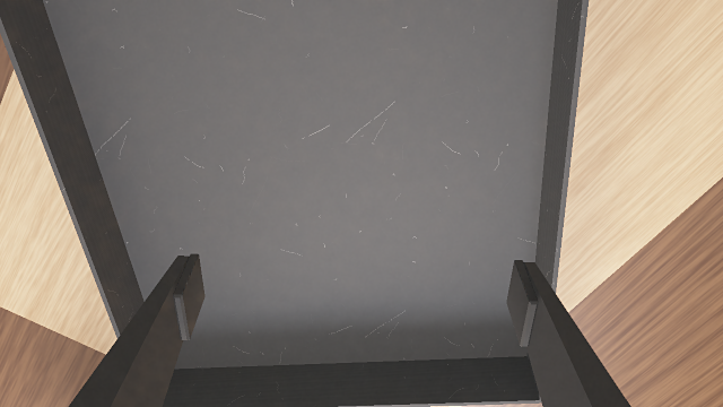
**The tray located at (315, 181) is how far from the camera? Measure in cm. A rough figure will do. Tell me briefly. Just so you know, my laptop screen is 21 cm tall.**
Roughly 27 cm from the viewpoint.

